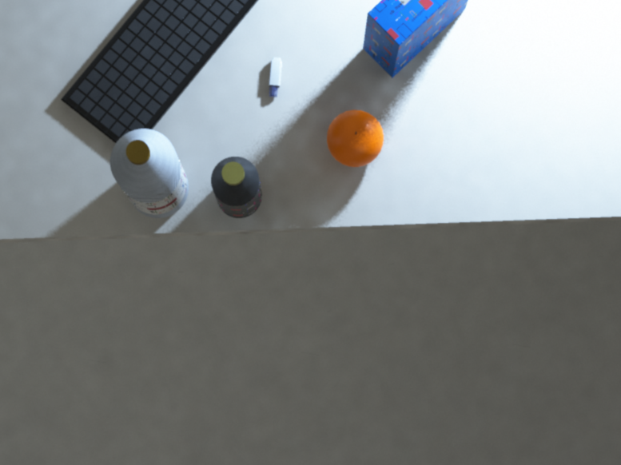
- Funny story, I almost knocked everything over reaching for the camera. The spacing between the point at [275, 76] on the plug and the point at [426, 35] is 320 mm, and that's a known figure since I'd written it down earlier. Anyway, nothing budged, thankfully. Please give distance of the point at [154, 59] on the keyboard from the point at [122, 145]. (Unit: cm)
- ~41 cm
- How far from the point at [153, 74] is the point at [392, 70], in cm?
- ~48 cm
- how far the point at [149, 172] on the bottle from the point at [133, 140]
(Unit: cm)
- ~7 cm
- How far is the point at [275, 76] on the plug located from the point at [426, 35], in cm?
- 32 cm
